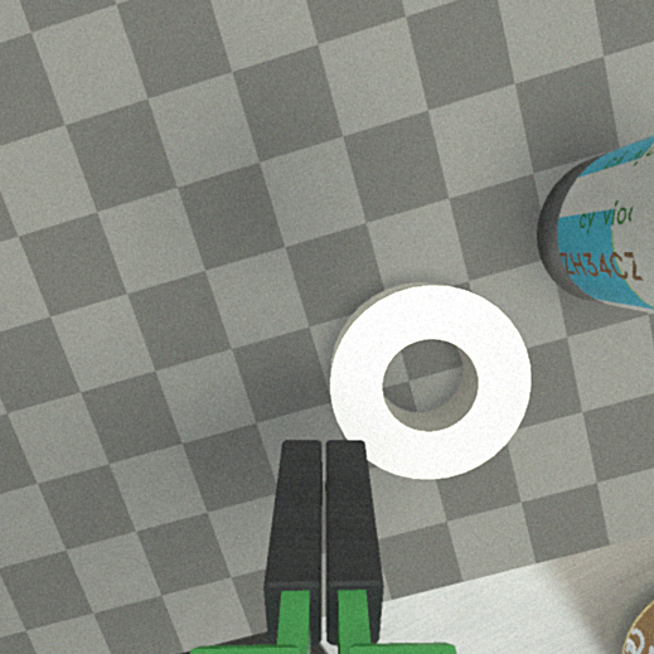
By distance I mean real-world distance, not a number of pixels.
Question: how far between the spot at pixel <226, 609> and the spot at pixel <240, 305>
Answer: 12.5 centimetres.

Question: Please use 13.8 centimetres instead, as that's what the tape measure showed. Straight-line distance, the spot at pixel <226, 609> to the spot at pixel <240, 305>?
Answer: 13.8 centimetres.

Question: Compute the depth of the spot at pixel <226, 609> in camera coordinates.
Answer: 20.2 centimetres.

